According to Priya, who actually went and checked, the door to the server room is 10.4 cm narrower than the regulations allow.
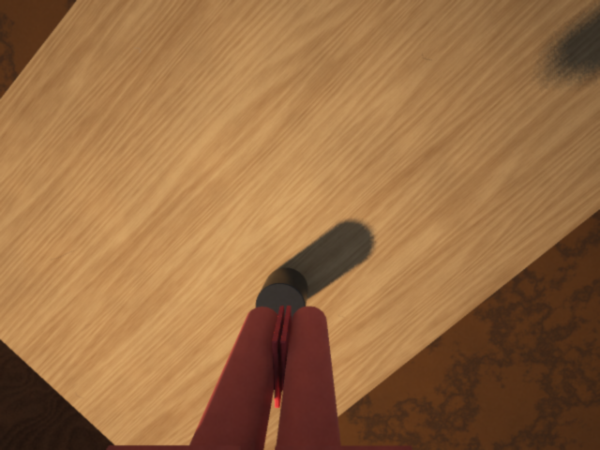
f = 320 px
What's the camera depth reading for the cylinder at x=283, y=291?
19.5 cm
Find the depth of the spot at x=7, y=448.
46 cm
